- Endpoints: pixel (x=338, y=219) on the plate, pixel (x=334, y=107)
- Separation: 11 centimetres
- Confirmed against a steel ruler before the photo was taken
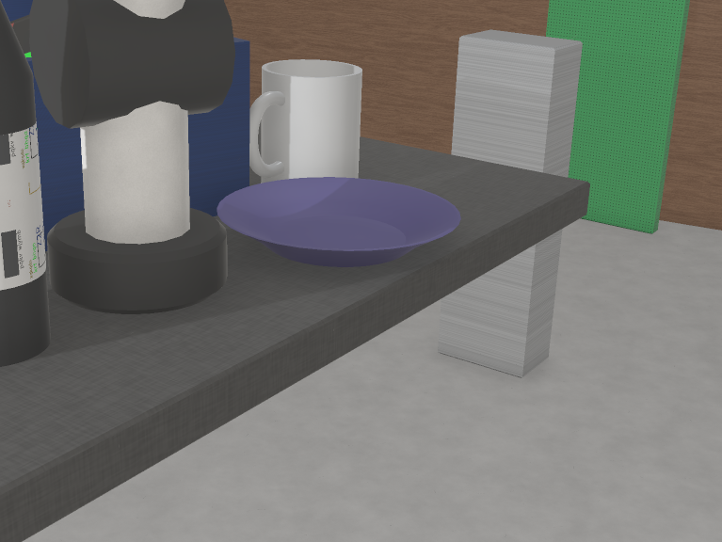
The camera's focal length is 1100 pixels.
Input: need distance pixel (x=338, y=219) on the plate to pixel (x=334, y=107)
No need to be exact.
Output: 11 centimetres
